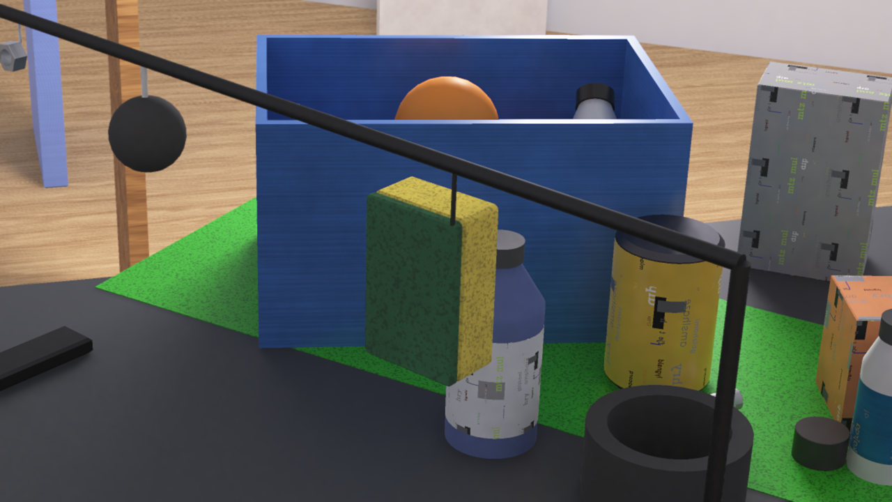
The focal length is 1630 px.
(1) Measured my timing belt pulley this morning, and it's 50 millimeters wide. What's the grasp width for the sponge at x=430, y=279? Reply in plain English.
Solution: For the sponge at x=430, y=279, the width is 65 millimeters.
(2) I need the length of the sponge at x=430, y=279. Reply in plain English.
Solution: The longest visible dimension of the sponge at x=430, y=279 is 96 millimeters.
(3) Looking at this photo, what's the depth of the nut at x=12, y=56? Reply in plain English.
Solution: The nut at x=12, y=56 sits 949 millimeters from the camera.
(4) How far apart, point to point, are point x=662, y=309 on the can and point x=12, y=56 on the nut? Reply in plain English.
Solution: Measured in 3D, the distance from point x=662, y=309 on the can to point x=12, y=56 on the nut is 445 millimeters.
